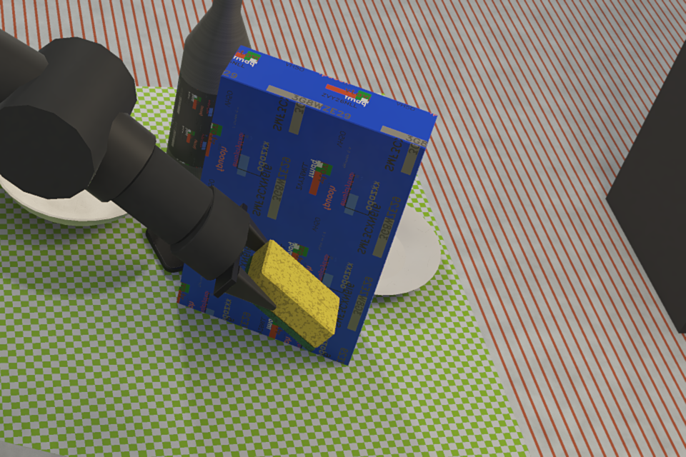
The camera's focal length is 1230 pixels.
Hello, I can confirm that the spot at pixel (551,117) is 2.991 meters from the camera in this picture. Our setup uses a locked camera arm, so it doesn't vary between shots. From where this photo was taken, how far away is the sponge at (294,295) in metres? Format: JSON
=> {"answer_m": 1.081}
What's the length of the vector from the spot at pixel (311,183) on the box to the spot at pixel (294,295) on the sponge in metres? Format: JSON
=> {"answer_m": 0.143}
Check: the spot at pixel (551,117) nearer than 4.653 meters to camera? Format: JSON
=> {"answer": true}
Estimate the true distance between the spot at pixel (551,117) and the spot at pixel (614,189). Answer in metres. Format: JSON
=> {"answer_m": 0.31}
